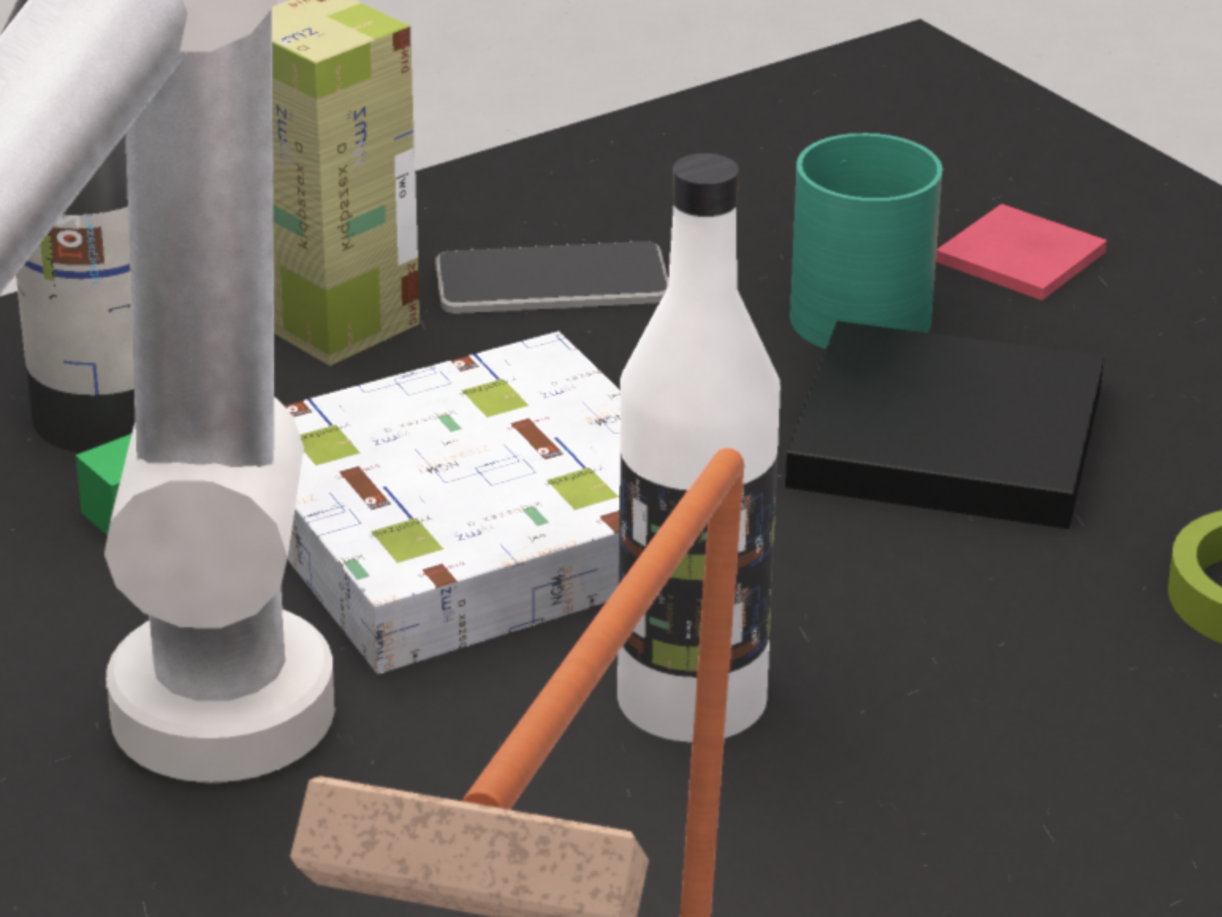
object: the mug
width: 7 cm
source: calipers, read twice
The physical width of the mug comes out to 7 cm.
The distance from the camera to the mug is 147 cm.
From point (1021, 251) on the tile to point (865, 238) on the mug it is 14 cm.
